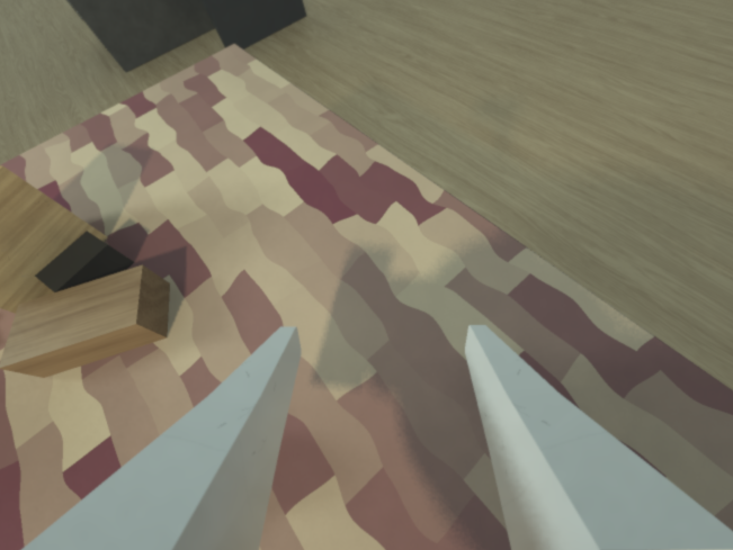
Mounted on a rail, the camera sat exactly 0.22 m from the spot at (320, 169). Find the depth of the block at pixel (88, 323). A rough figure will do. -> That's 0.16 m.
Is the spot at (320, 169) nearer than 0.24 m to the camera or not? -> yes
